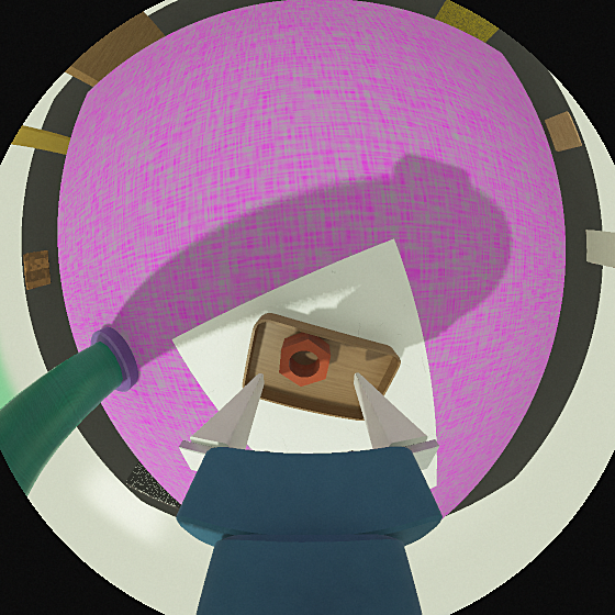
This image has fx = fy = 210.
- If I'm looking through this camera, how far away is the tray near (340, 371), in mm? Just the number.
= 186
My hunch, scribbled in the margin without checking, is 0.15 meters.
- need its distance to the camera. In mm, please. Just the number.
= 186
